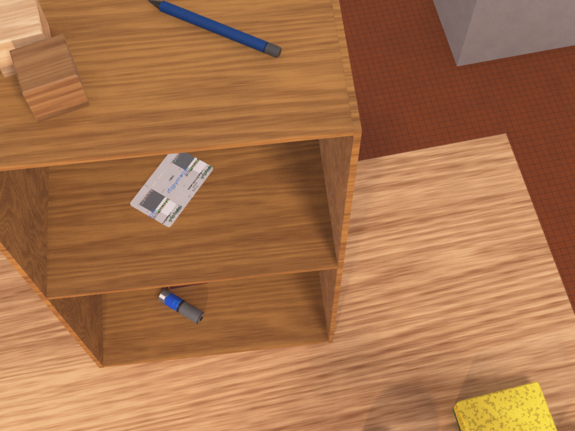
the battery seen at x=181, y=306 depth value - 109.6 centimetres
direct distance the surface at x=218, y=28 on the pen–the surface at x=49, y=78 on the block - 13.9 centimetres
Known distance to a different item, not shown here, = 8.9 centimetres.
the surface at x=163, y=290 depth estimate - 112.5 centimetres
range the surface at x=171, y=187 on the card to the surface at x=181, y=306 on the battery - 25.8 centimetres
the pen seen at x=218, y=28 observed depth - 63.6 centimetres
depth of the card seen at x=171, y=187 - 88.9 centimetres
